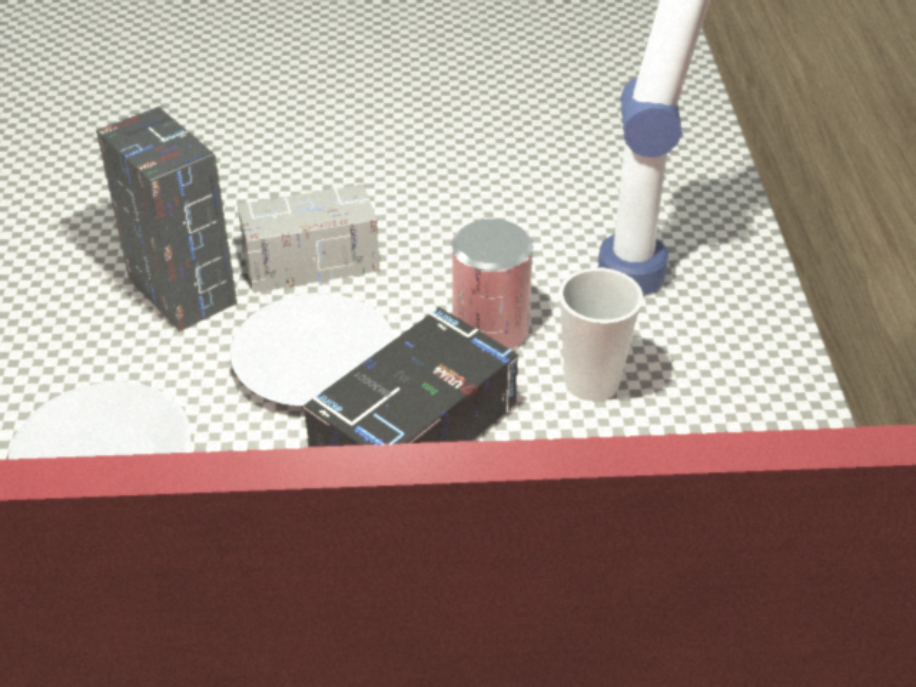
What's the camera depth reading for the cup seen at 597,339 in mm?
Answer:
About 1099 mm.
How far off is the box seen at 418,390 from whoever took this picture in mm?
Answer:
About 1082 mm.
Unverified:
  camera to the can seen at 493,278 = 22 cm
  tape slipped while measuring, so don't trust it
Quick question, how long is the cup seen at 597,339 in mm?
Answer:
About 117 mm.
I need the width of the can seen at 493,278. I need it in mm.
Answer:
About 73 mm.
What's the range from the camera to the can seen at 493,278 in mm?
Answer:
About 1138 mm.
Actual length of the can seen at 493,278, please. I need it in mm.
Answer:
About 106 mm.
